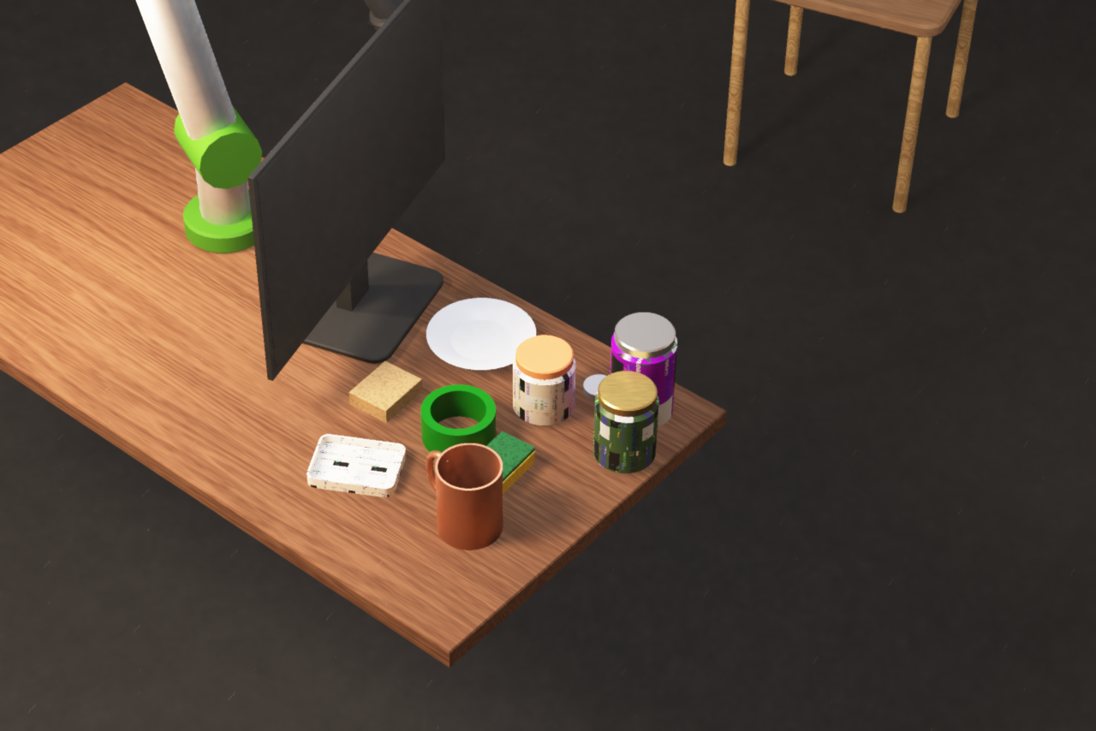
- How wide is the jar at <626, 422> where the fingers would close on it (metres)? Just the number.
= 0.08
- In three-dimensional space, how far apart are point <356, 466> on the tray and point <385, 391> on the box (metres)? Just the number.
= 0.13
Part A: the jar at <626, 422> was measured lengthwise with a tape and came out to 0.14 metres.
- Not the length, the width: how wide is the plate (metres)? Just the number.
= 0.16
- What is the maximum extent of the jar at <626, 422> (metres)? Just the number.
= 0.14
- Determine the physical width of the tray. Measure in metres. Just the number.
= 0.12
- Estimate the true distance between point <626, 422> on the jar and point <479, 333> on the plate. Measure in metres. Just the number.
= 0.37
